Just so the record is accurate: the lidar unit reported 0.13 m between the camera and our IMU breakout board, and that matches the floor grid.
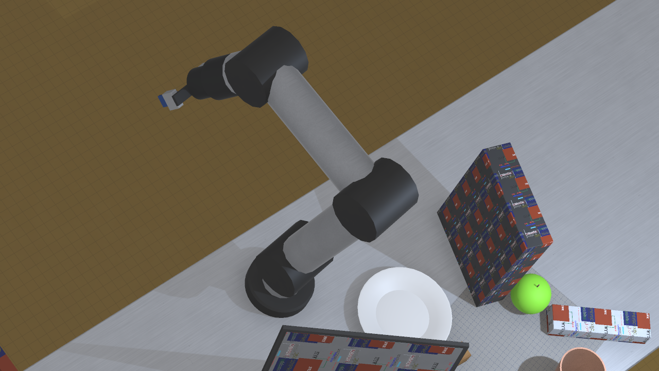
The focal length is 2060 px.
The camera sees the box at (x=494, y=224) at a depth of 3.77 m.
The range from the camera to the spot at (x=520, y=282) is 3.9 m.
